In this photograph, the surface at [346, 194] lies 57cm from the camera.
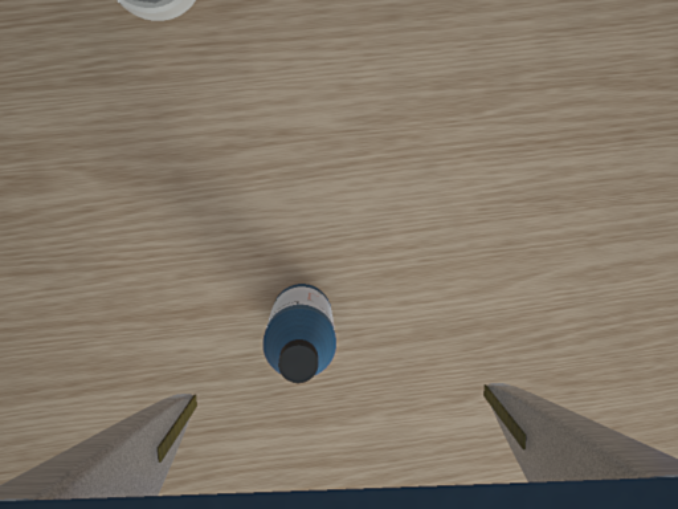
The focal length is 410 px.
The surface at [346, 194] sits 57cm from the camera.
